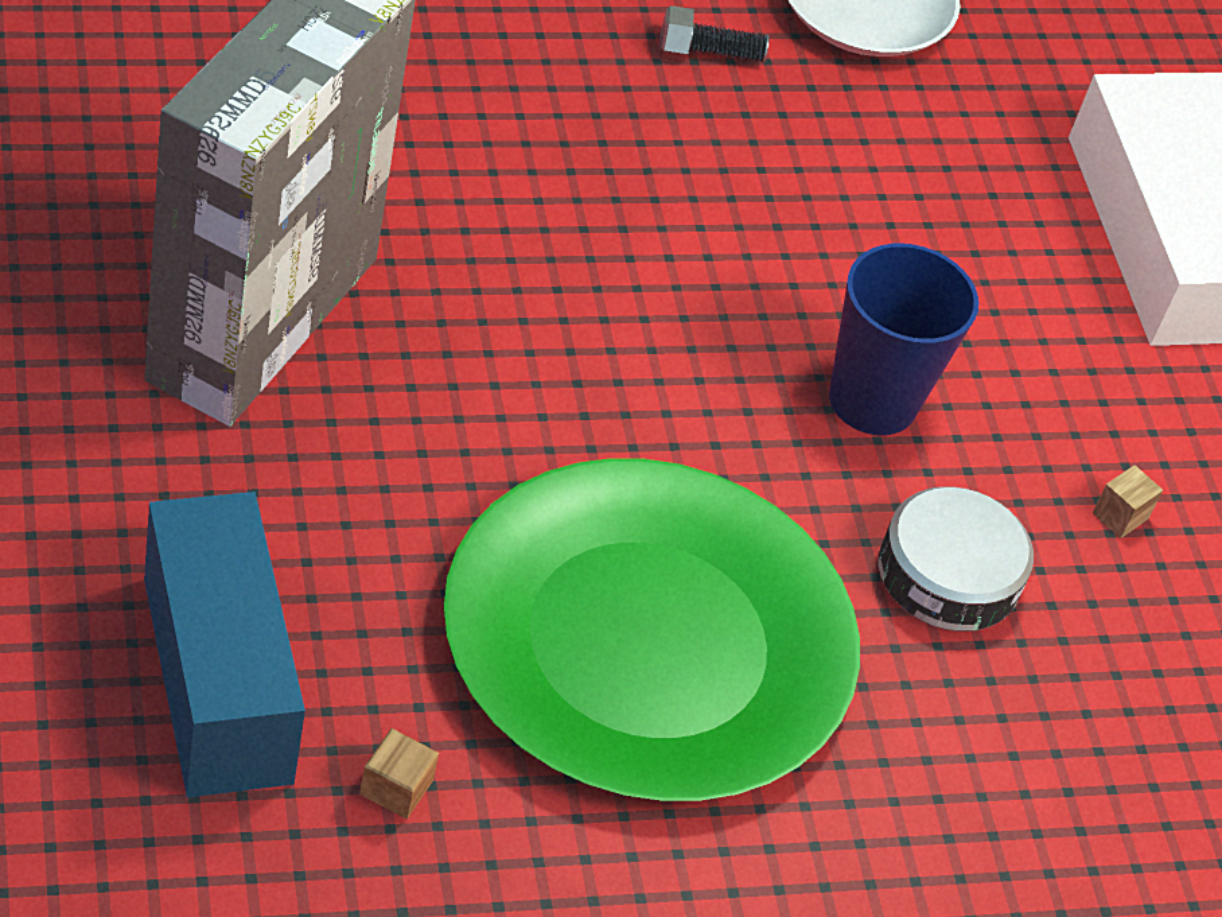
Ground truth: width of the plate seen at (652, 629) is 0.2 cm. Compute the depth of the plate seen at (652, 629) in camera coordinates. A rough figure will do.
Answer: about 1.6 m
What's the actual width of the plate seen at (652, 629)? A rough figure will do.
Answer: Roughly 0.2 m. The 0.2 cm figure must have the wrong number or unit.
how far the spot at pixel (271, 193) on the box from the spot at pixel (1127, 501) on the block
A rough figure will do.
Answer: about 0.5 m
